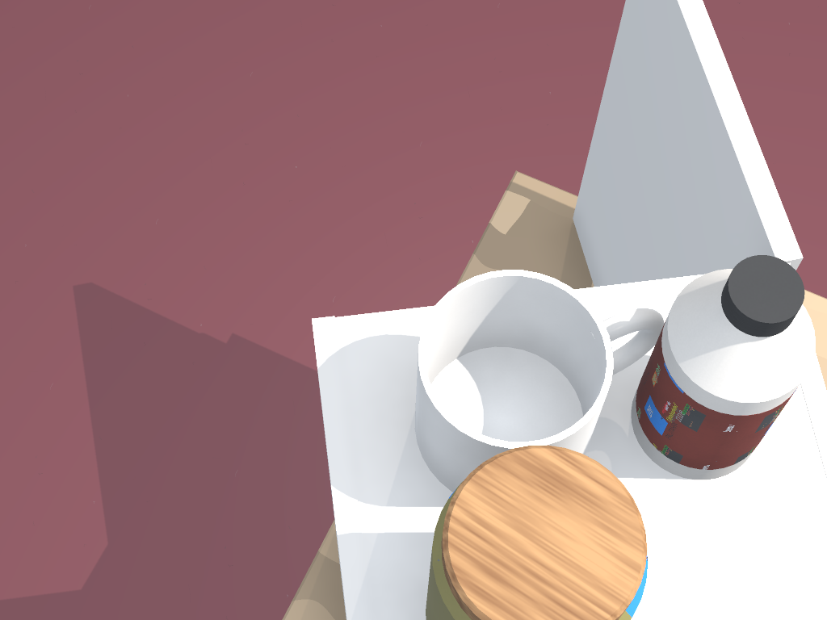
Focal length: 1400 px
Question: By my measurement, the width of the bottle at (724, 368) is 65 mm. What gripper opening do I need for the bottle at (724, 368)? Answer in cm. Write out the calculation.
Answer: True size ≈ 6.5 cm (given)
So the width is 6.5 cm.
